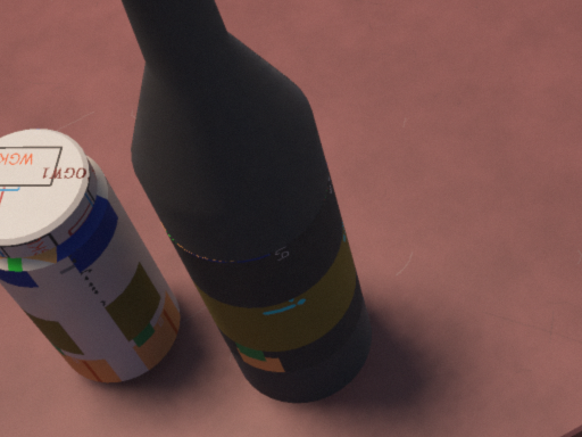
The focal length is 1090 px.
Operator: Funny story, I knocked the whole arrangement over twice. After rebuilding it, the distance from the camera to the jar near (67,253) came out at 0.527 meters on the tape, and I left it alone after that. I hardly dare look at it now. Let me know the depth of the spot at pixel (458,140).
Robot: 0.689 meters
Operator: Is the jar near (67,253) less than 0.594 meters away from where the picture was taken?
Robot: yes
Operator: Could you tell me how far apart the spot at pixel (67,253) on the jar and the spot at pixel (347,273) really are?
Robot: 0.137 meters
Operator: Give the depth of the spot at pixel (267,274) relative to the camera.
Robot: 0.492 meters
